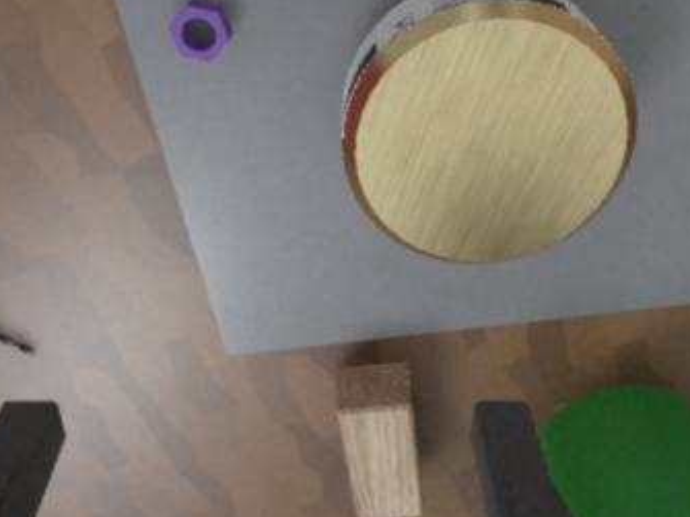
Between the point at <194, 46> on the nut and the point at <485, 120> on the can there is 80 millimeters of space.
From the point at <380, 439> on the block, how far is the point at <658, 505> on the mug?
approx. 88 millimeters
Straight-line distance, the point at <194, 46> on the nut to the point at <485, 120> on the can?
80 millimeters
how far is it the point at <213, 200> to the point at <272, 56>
approx. 51 millimeters
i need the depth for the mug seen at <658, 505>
approx. 237 millimeters
